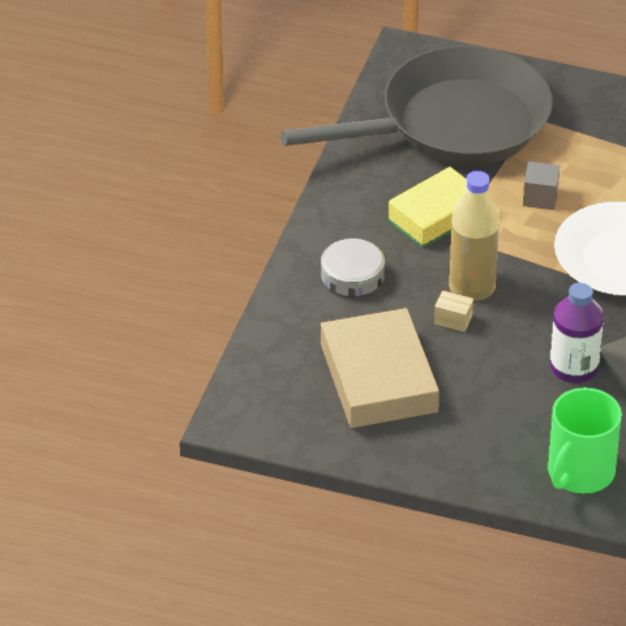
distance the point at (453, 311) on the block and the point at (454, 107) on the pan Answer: 0.45 m
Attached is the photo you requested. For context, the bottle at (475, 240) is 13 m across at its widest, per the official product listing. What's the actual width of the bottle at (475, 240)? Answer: That 13 m doesn't fit this picture. I'd estimate 0.06 m.
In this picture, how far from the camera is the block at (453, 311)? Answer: 3.8 m
